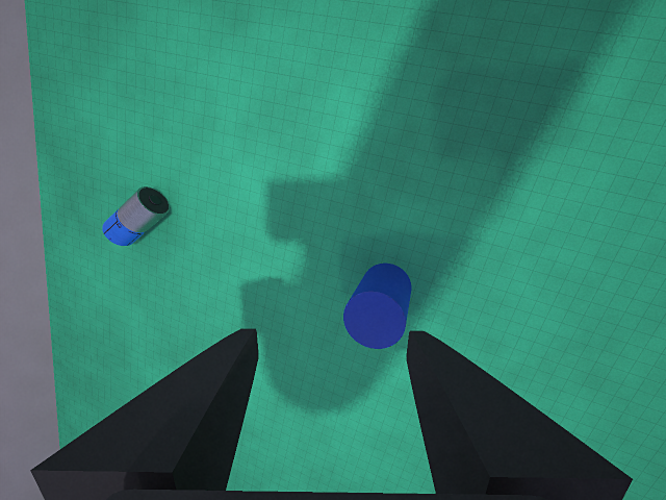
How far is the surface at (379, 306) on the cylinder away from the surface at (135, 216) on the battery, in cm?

about 19.6cm

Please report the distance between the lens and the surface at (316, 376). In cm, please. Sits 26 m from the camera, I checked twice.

26 m can't be right. It looks like about 26cm.

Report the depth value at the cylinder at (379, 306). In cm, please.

about 17.1cm

